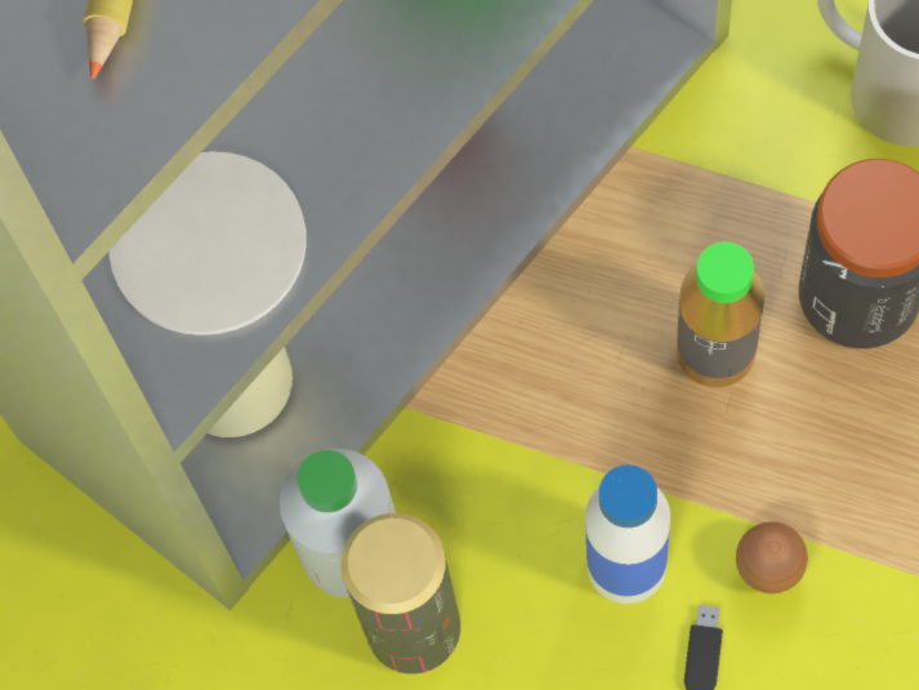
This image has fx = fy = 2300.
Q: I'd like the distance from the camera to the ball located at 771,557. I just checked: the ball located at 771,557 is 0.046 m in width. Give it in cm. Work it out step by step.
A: Actual size ≈ 4.6 cm (given)
Endpoints: (736, 557), (807, 557)
Apparent size = 807 − 736 = 71 px
Distance = focal length × actual size / apparent size = 2300 × 4.6 / 71 = 149.0 cm
